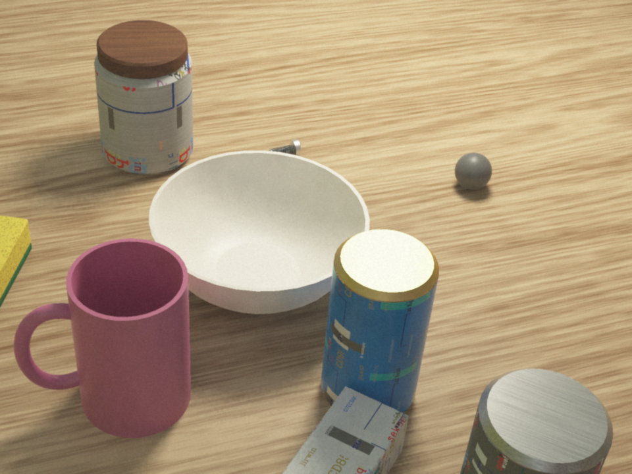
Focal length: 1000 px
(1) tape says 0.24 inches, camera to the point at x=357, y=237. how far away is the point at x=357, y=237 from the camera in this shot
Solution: I think there's been a mix-up: it looks like 25.1 inches, not 0.24 inches.
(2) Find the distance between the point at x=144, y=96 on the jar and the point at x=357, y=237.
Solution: It comes to 10.5 inches.
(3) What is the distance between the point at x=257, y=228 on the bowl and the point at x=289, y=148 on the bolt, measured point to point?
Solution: My estimate is 4.4 inches.
